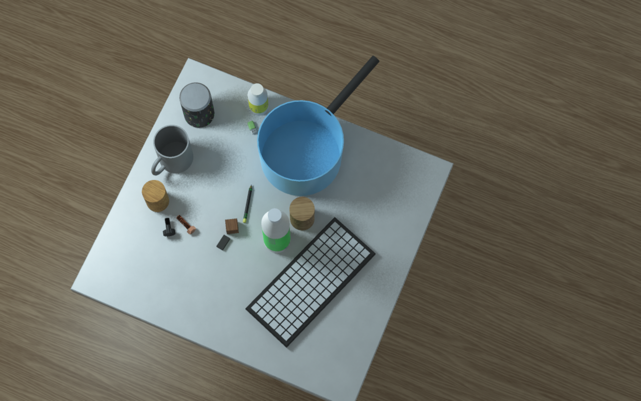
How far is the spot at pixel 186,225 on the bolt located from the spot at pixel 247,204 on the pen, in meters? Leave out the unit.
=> 0.15
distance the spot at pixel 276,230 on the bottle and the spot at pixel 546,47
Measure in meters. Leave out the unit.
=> 1.57
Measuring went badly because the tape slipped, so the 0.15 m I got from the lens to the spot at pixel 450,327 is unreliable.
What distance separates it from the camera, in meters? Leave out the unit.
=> 3.36
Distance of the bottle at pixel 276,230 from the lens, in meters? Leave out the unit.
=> 2.45
